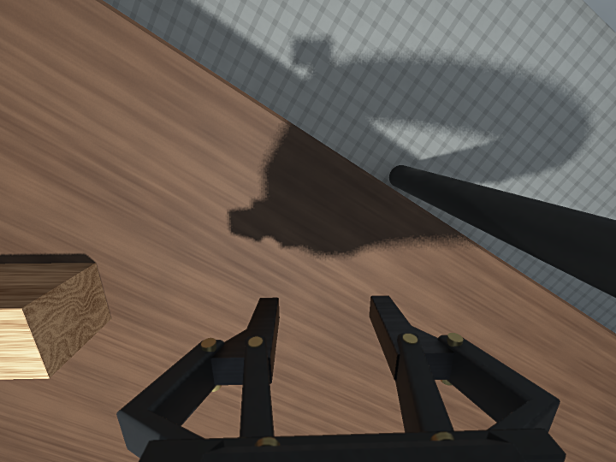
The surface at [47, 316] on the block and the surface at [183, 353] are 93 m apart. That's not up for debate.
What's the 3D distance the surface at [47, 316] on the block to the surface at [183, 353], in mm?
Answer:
I think there's been a mix-up: it looks like 93 mm, not 93 m.
